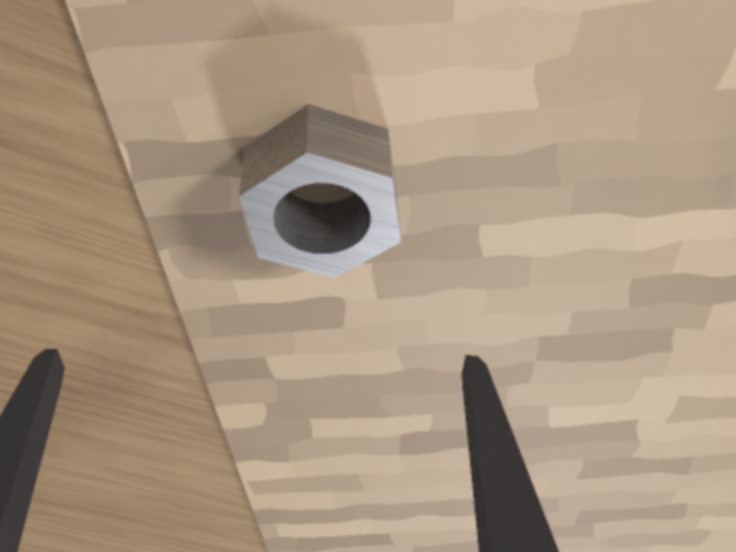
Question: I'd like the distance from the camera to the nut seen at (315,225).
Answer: 15.2 cm

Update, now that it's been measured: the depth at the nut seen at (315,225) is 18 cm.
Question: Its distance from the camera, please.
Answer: 18 cm

